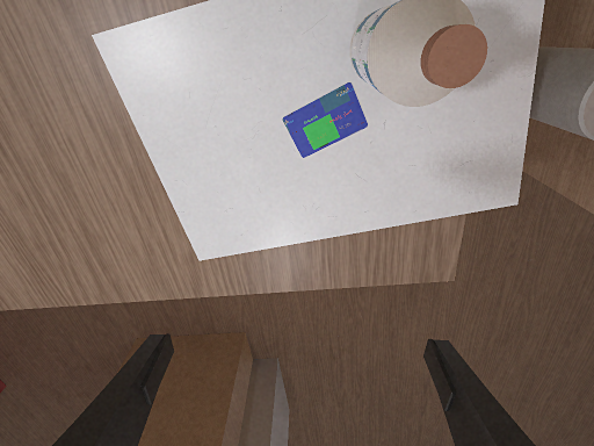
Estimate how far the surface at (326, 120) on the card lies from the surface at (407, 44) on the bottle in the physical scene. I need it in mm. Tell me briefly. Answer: 178 millimetres
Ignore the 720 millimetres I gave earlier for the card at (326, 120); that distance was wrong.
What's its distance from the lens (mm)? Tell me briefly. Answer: Somewhere near 364 millimetres.
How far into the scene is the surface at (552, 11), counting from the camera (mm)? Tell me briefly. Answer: About 669 millimetres from the camera.
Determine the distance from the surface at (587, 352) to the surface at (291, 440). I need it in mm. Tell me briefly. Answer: Around 1801 millimetres, point to point.
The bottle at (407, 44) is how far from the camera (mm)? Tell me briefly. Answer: Roughly 190 millimetres.
